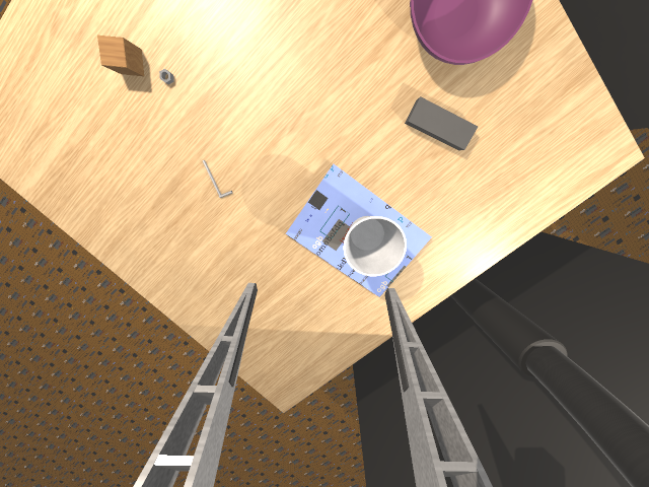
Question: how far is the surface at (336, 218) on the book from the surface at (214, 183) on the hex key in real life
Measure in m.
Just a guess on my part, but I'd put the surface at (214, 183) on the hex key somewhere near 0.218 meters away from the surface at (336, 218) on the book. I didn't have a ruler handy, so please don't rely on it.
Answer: 0.212 meters

